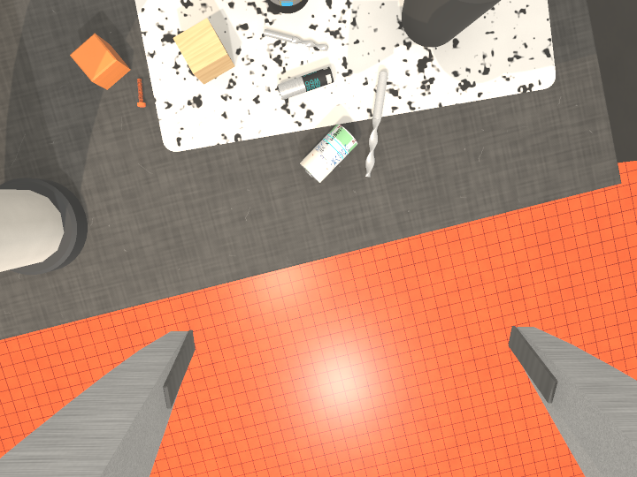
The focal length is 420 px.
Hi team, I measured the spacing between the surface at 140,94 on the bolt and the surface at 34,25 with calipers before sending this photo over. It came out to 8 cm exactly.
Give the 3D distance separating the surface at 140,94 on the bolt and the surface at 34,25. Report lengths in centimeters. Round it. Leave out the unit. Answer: 8
